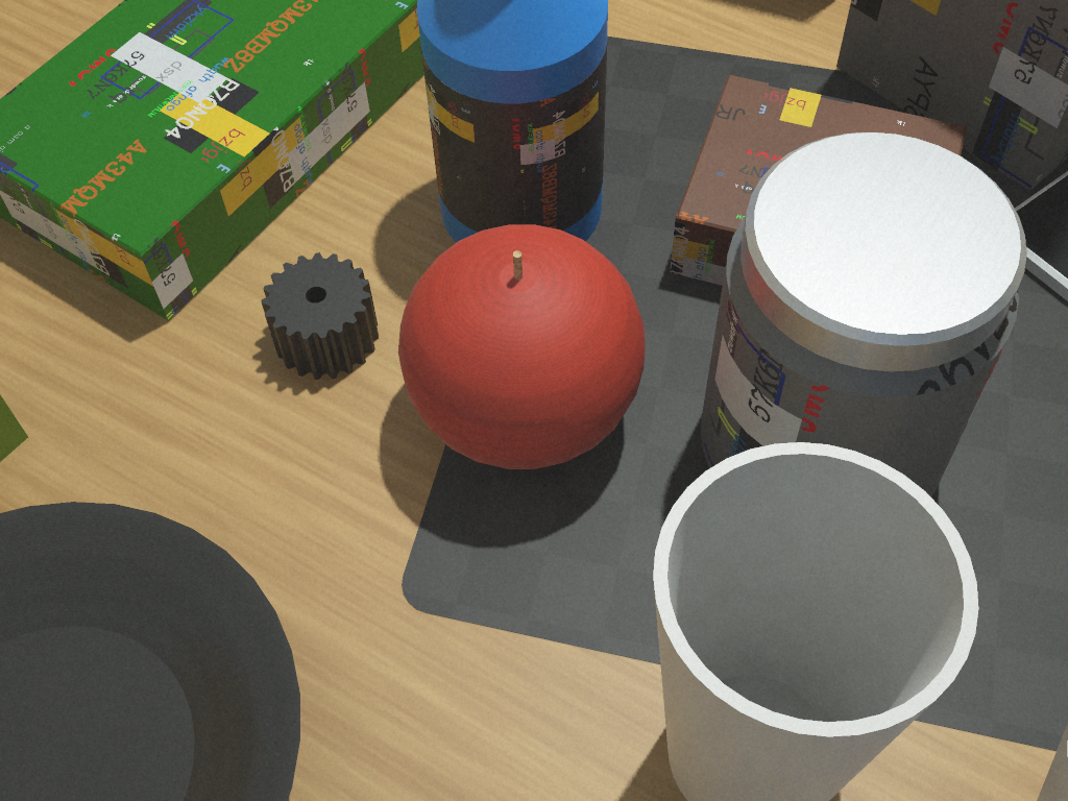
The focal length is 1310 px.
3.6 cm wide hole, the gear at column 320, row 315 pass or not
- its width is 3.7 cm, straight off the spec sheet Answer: nope
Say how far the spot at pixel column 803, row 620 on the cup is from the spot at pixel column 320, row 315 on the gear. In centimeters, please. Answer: 19.3 cm
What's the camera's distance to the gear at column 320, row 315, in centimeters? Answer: The camera is 45.1 cm from the gear at column 320, row 315.
